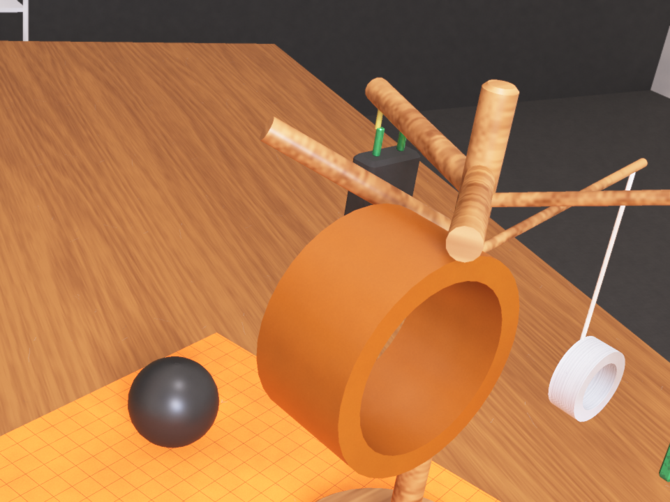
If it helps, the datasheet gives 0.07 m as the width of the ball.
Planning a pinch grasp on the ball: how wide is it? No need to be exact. 0.07 m
